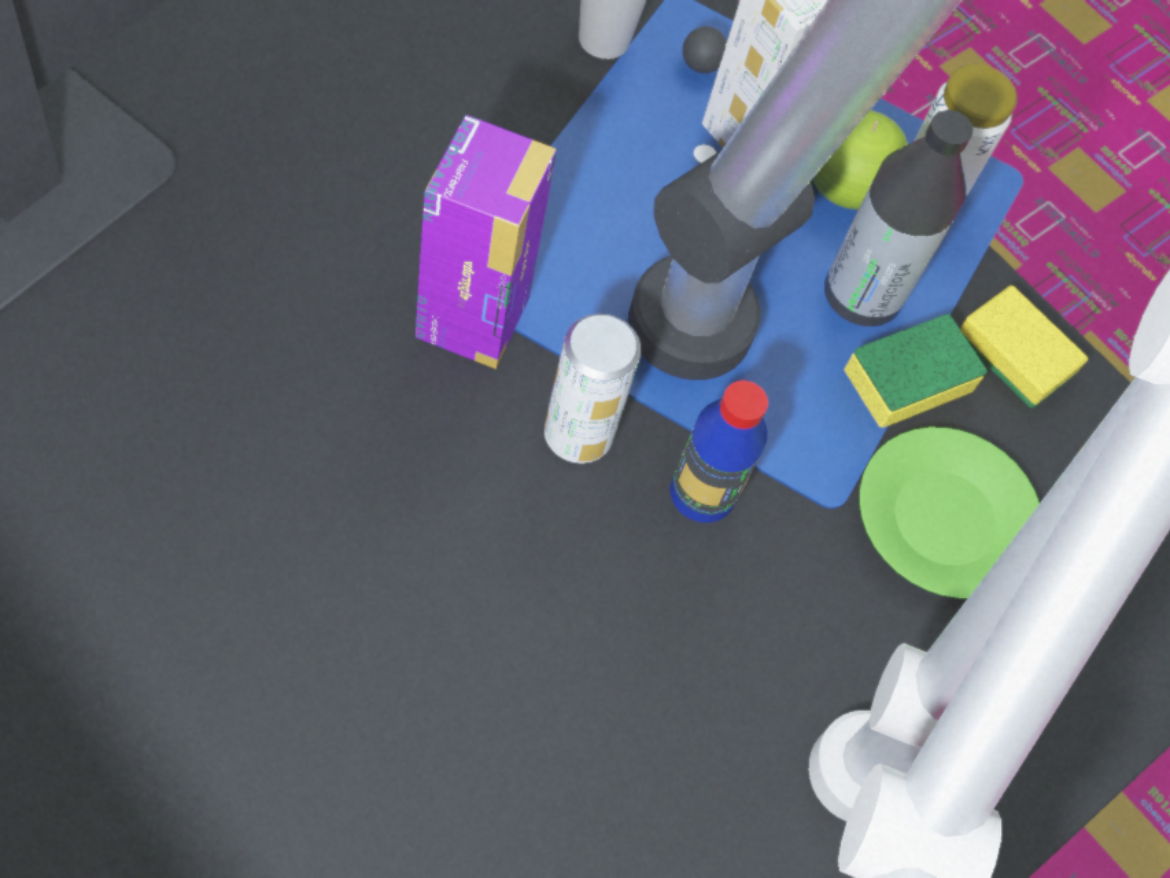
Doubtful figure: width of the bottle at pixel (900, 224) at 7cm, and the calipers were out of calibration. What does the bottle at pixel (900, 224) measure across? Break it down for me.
Distance from the camera ≈ 112.9 cm
Edges: (864, 197), (943, 236)
Apparent size = √((943 − 864)² + (236 − 197)²) = 88 px
Focal length ≈ 1530 px
Physical size = distance from the camera × apparent size ÷ focal length = 112.9 × 88 ÷ 1530 = 6.5 cm
